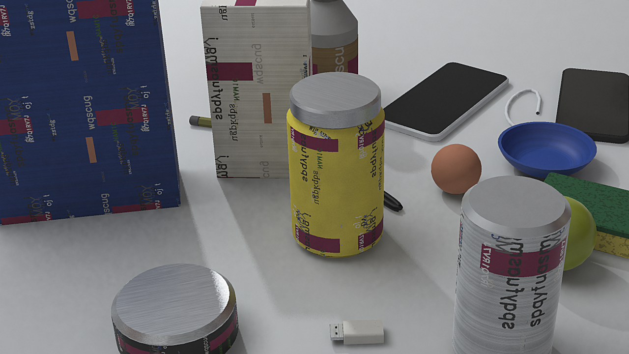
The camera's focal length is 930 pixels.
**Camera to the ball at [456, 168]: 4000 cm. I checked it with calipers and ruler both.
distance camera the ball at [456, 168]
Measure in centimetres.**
That 4000 cm doesn't fit this picture. I'd estimate 76.8 cm.

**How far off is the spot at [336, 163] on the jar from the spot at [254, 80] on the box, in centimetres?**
Straight line: 14.2 cm.

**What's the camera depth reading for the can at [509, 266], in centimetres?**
55.2 cm or so.

